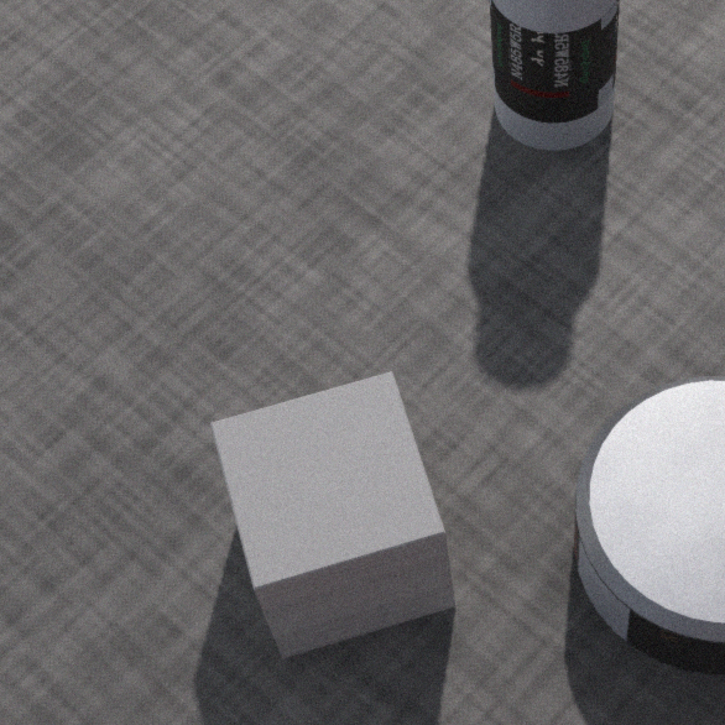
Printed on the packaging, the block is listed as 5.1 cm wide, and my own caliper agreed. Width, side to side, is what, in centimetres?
5.1cm
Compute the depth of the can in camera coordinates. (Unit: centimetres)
44.1cm
